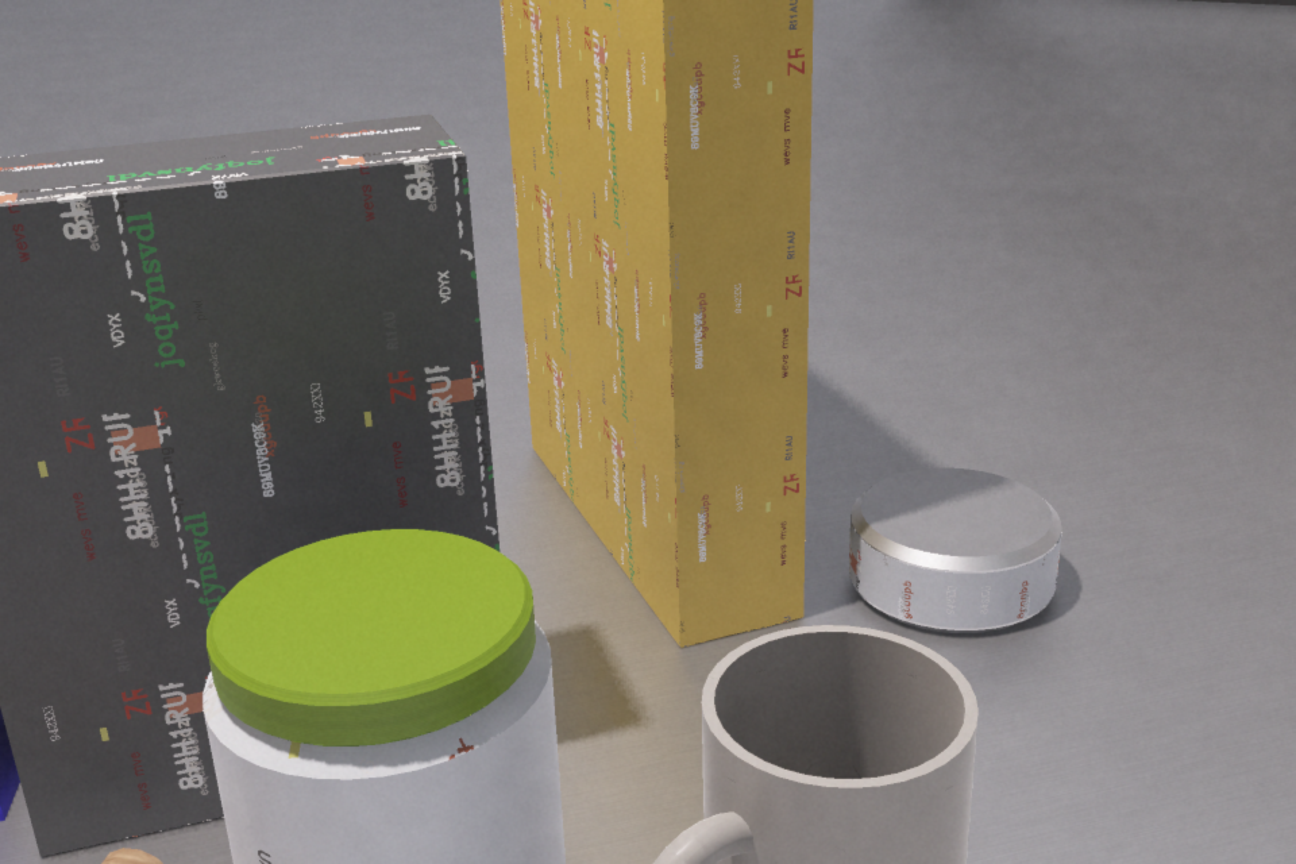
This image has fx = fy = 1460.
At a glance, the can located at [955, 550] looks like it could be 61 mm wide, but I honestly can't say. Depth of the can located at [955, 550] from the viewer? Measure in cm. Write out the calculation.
Real size: about 8.2 cm
Opposite edges: (849, 550), (1059, 550)
Size in pixels = 1059 - 849 = 210 px
Distance from the camera = focal length * real size / size in pixels = 1460 * 8.2 / 210 = 57.0 cm
